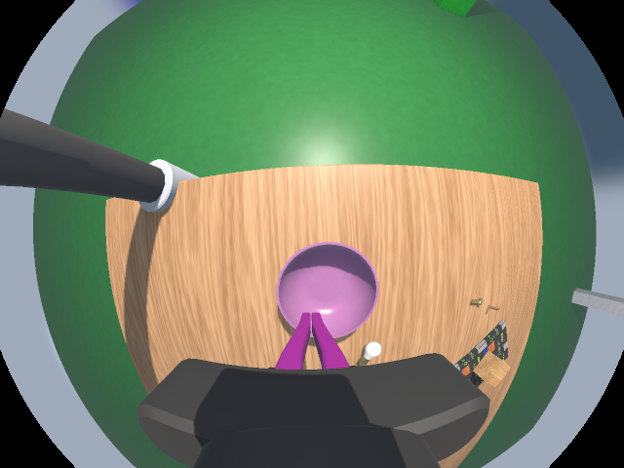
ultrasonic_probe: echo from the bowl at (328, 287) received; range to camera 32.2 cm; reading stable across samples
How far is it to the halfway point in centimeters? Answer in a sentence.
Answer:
That would be 16.1 cm.
